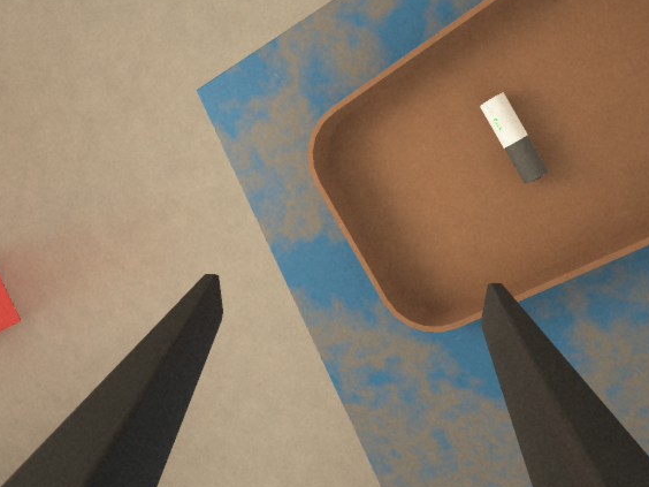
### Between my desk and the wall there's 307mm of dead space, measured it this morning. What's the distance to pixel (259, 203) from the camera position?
I'd estimate 419mm.

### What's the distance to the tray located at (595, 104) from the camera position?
302mm from the camera.

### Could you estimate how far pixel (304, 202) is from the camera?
Looks like 402mm.

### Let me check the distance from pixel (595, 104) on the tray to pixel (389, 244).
My estimate is 182mm.

